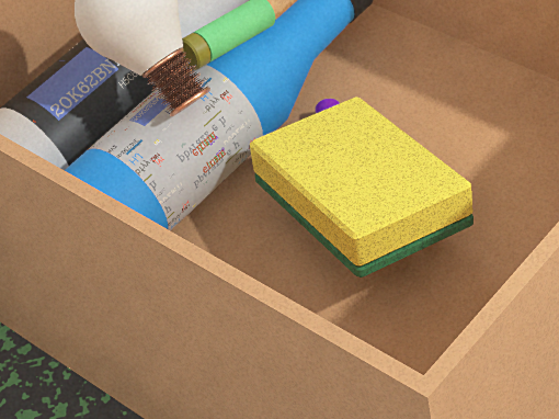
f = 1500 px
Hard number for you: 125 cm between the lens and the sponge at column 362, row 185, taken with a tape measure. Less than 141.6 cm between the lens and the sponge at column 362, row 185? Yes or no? Yes.
